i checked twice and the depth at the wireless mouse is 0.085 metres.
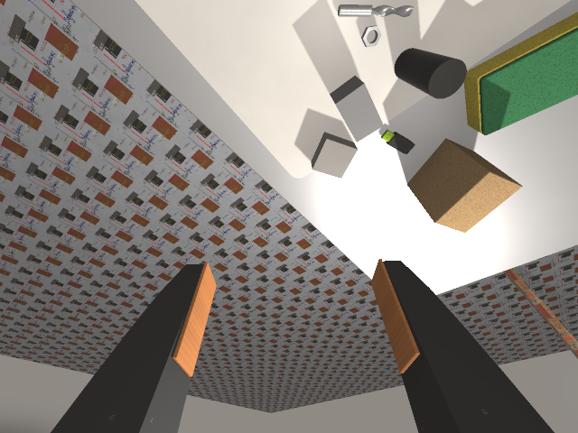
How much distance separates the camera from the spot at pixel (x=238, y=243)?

Around 1.527 metres.

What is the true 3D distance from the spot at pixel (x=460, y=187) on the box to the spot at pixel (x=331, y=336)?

Around 2.57 metres.

